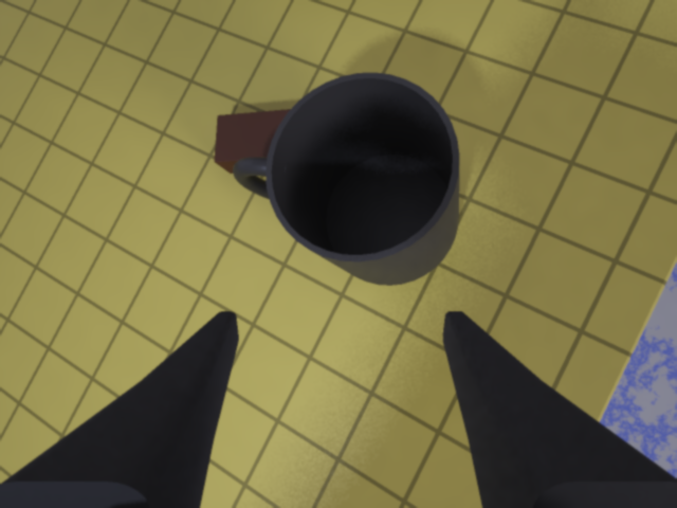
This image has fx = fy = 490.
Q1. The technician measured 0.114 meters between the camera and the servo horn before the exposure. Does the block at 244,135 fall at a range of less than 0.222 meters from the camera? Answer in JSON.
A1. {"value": false}

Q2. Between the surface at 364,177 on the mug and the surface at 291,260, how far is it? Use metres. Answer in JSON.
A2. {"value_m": 0.076}

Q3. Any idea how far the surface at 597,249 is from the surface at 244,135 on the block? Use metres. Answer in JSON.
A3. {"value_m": 0.236}

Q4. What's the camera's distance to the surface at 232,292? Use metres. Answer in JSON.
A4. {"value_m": 0.345}

